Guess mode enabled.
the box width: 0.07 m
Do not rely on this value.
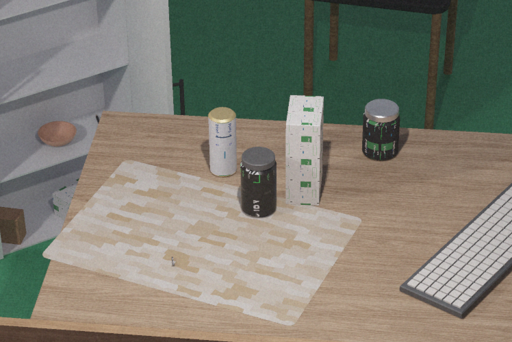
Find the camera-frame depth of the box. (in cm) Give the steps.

Real size ~ 6.7 cm
Edges: (286, 150), (322, 150)
Size in pixels = 322 - 286 = 36 px
Focal length ~ 1610 px
Depth = focal length * real size / size in pixels = 1610 * 6.7 / 36 = 299.6 cm
